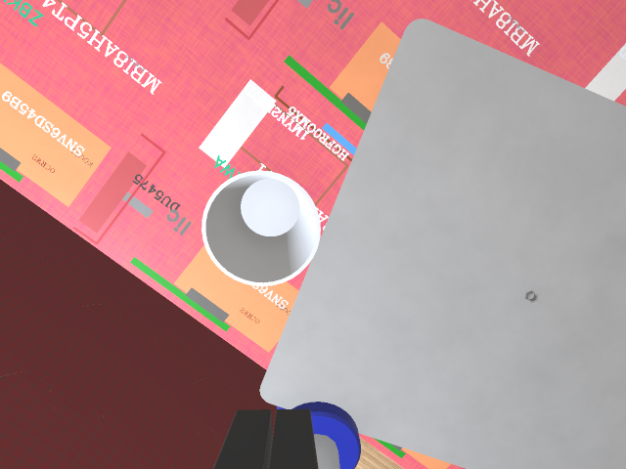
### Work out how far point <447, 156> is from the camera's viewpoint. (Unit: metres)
About 0.423m.

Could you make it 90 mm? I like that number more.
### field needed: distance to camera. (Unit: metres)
About 0.423m.

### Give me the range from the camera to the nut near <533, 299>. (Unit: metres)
About 0.454m.

